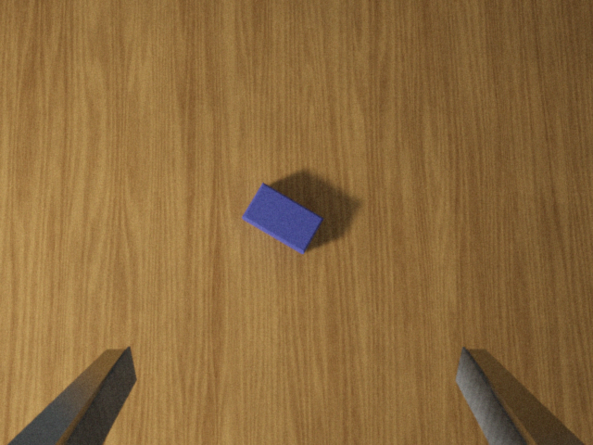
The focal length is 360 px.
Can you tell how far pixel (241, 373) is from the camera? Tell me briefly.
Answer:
About 0.228 m from the camera.
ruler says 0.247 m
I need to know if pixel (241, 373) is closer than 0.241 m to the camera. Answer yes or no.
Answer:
No
